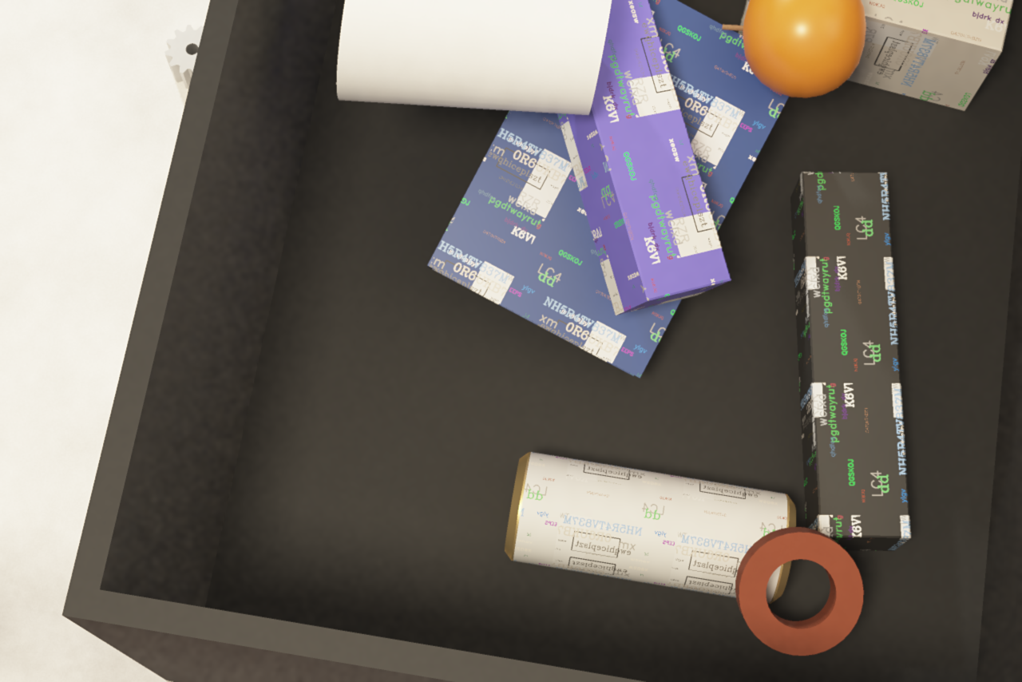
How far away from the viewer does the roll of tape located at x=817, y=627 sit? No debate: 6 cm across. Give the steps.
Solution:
Actual size ~ 6.0 cm (given)
Opposite edges: (744, 618), (854, 563)
Size in the image = sqrt((854 - 744)**2 + (618 - 563)**2) = 123 px
Focal length ~ 1750 px
Distance from the camera = focal length * actual size / size in the image = 1750 * 6.0 / 123 = 85.4 cm
